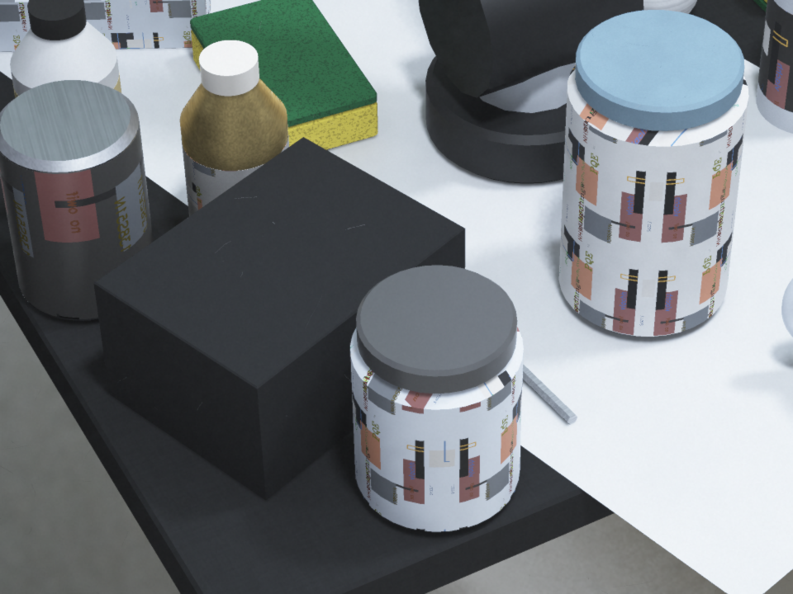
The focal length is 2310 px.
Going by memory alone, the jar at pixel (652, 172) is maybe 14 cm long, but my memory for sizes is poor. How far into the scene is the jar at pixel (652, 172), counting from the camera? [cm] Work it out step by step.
True size ≈ 16.9 cm
Endpoints: (646, 335), (661, 10)
Size in pixels = √((661 - 646)² + (335 - 10)²) = 325 px
Depth = focal length × true size / size in pixels = 2310 × 16.9 / 325 = 120.1 cm
